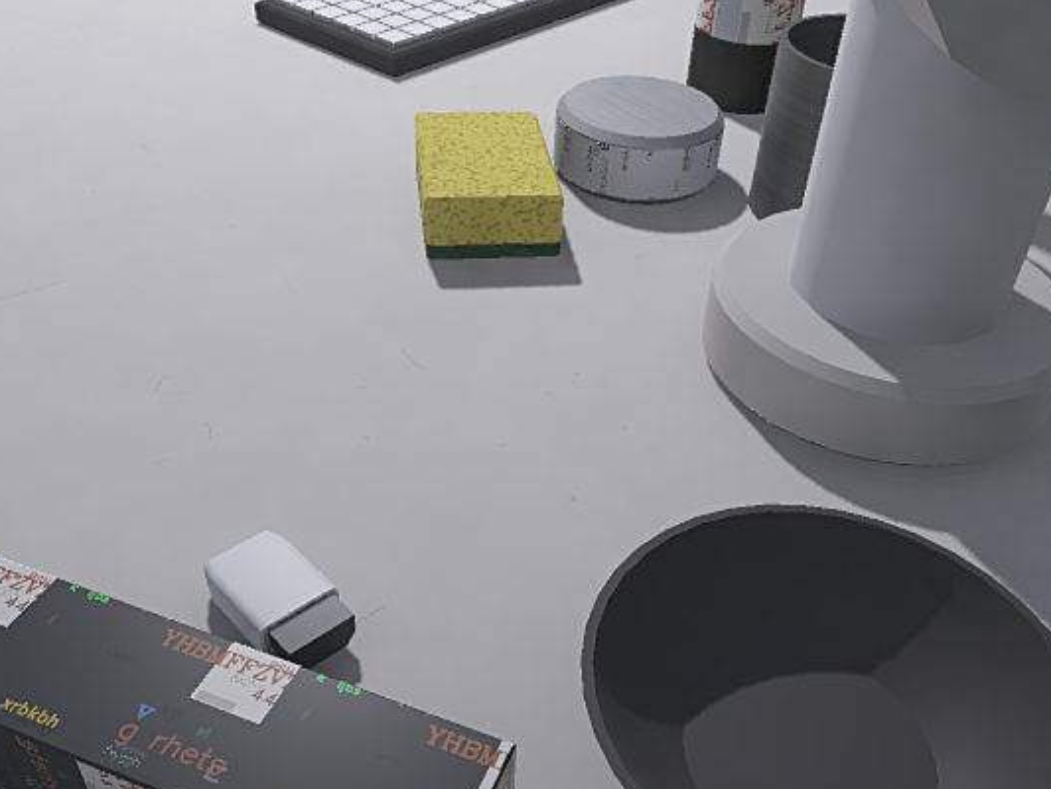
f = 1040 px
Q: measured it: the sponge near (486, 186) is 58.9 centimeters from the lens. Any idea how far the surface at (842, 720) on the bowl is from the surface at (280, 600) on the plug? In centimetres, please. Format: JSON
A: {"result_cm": 20.6}
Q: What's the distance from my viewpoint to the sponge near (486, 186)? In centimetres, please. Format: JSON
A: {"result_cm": 58.9}
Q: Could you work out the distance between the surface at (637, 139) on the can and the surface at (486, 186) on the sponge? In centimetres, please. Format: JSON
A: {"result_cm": 10.9}
